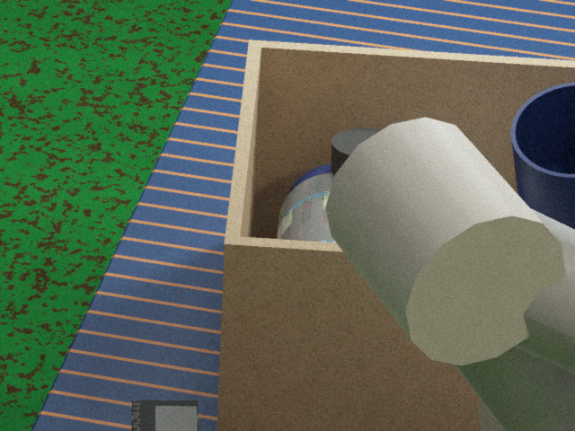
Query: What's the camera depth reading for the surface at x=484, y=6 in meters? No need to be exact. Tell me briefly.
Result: Estimated at 2.2 m.
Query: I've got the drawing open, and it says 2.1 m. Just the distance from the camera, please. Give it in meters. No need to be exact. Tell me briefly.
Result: Depth: 2.1 m.
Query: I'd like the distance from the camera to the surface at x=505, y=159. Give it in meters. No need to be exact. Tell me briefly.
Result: That's 1.7 m.
